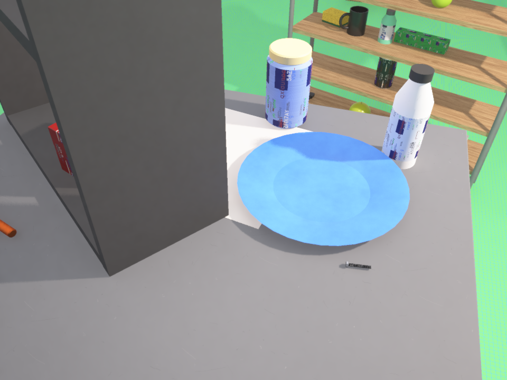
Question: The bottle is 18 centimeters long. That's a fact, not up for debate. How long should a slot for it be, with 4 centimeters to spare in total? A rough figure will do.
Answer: 22 centimeters

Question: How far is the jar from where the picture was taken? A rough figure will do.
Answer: 87 centimeters

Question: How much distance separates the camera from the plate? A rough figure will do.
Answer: 81 centimeters

